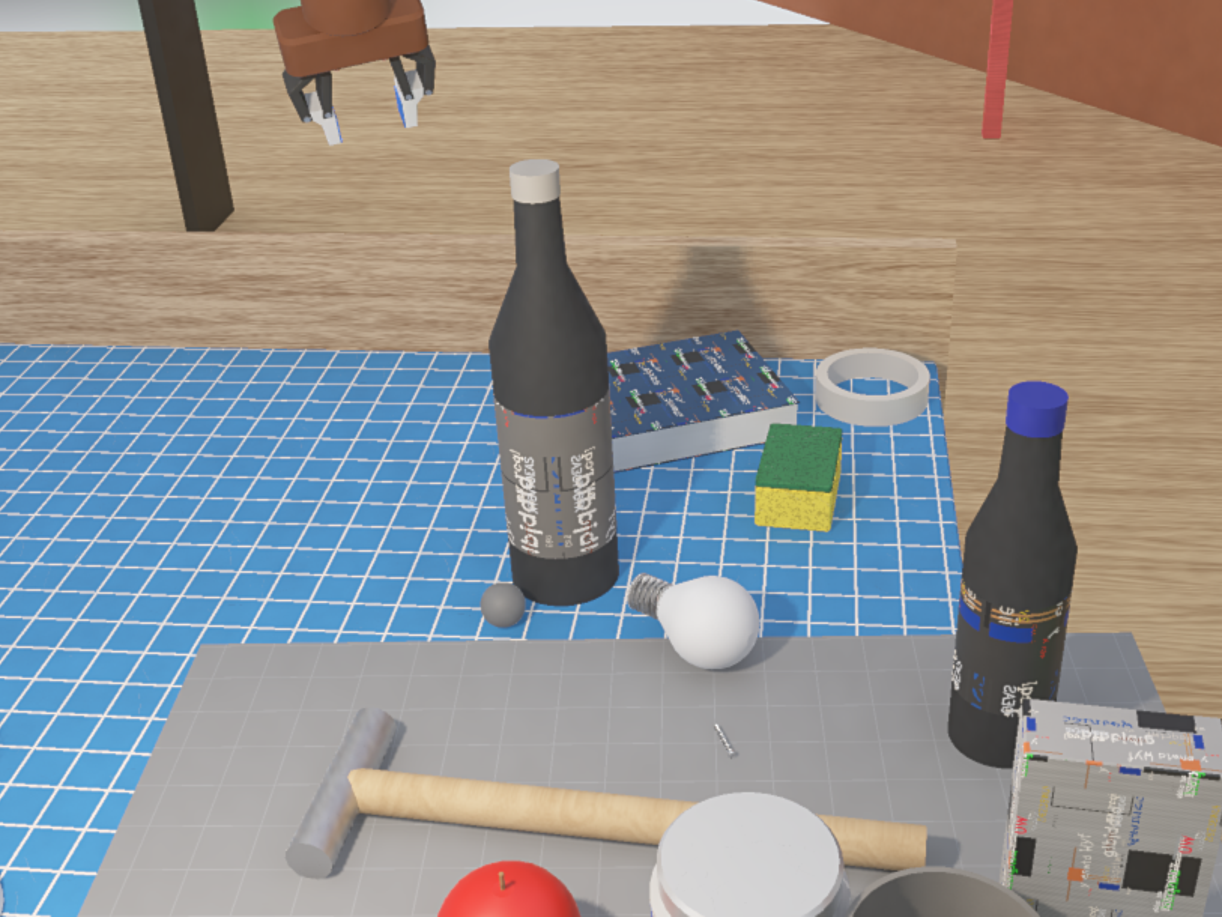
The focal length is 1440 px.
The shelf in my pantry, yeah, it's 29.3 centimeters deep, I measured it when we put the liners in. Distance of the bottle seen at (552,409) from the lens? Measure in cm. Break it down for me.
Real span: about 7.3 cm
Opposite edges: (494, 385), (608, 379)
Apparent span = sqrt((608 - 494)^2 + (385 - 379)^2) = 114 px
Depth = focal length * real span / apparent span = 1440 * 7.3 / 114 = 92.2 cm
